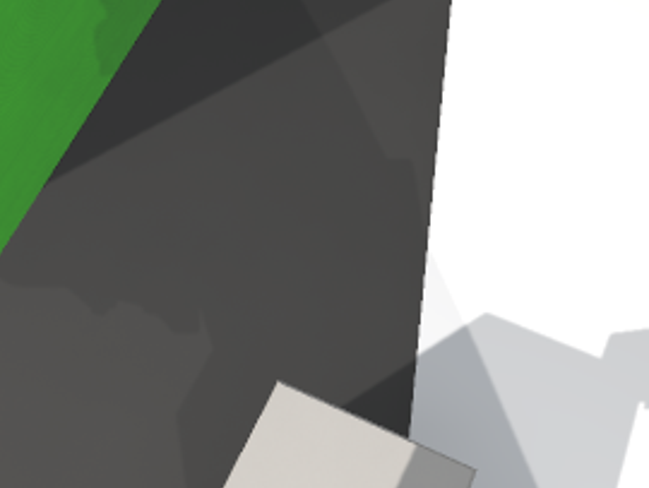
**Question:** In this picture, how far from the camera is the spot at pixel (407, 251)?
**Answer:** Approx. 9.7 in.

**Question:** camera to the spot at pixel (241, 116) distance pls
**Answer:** Approx. 10.7 in.

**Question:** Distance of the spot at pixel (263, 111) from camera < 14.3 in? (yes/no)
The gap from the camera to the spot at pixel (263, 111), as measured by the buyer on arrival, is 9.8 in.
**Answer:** Yes.

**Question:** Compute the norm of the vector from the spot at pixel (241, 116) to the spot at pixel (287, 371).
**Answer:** Approx. 3.3 in.

